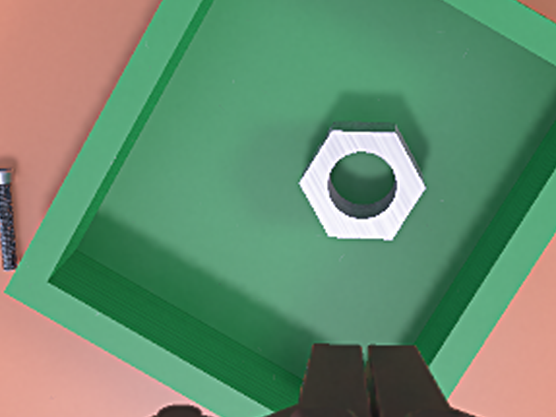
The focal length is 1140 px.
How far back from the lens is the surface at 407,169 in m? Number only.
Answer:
0.268
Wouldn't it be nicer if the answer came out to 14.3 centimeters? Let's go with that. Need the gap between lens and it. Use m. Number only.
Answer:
0.268
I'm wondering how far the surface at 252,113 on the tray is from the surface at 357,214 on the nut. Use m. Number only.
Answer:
0.036
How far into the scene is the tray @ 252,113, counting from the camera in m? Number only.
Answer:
0.282
